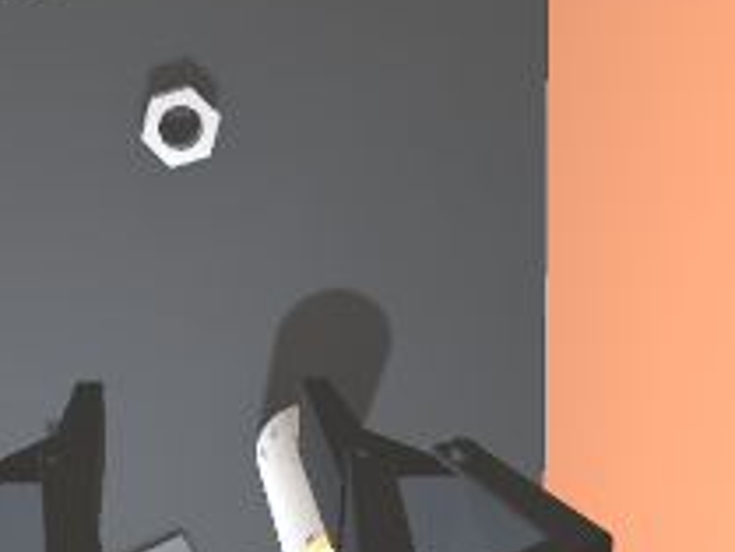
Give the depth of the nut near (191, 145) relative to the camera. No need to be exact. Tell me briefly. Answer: Somewhere near 15 inches.
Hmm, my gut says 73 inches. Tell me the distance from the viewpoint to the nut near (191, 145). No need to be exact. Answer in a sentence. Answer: I'd say 15 inches.
